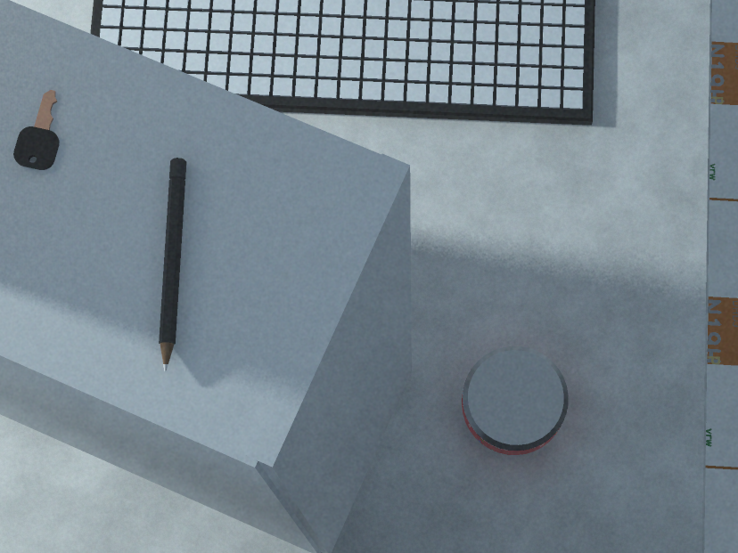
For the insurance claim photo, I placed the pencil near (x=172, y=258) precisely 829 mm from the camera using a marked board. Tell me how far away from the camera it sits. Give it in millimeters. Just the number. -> 829
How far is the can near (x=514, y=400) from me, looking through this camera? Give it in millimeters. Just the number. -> 1356
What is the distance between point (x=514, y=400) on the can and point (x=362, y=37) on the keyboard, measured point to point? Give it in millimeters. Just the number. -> 343
